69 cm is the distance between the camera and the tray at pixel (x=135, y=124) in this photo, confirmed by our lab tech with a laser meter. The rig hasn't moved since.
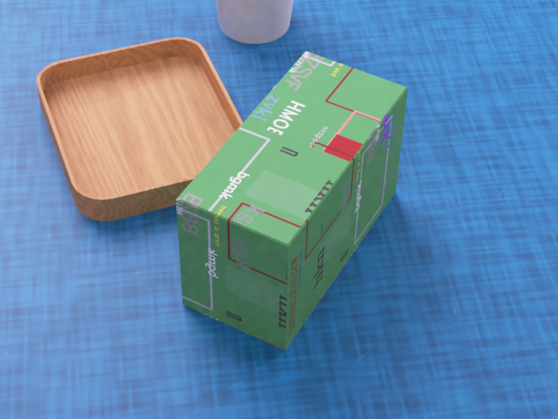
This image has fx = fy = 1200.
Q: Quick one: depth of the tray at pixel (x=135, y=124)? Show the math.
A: Distance ≈ 69.0 cm (your figure)
No estimate is needed, so the answer is 69.0 cm.
